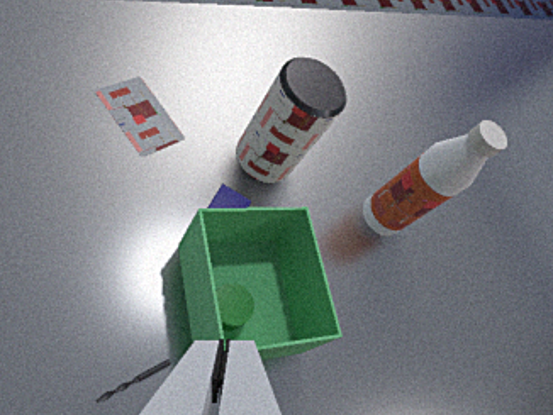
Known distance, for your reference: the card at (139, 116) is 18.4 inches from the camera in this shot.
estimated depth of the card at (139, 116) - 18.4 inches.
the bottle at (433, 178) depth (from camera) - 17.5 inches.
